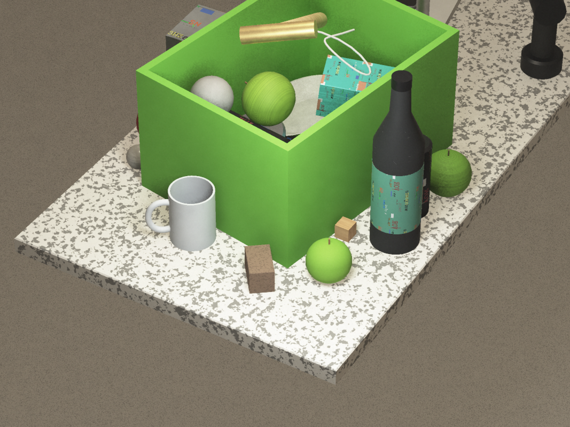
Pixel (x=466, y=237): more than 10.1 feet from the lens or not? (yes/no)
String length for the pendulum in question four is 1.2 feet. Yes
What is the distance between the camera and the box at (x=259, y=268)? About 10.2 feet
